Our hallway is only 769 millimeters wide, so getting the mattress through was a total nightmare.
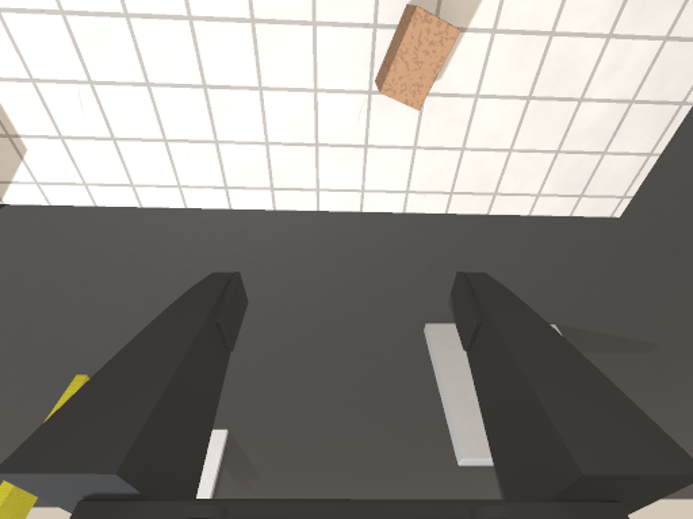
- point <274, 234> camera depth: 1405 millimeters
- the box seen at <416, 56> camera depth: 292 millimeters
